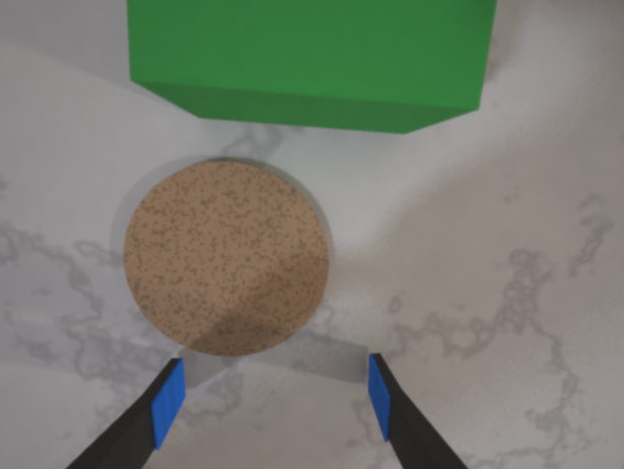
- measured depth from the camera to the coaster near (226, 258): 137 mm
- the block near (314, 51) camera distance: 73 mm
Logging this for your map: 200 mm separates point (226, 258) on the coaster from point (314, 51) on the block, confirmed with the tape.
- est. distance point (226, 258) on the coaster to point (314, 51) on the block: 200 mm
